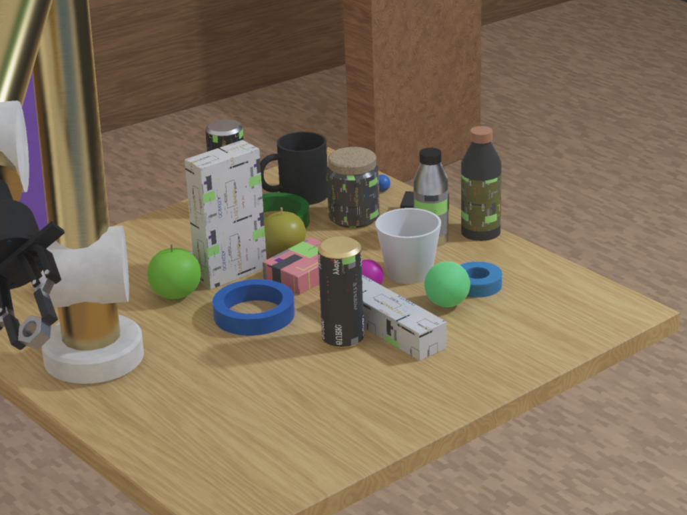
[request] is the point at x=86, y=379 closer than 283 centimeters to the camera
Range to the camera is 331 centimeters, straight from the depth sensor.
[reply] No.
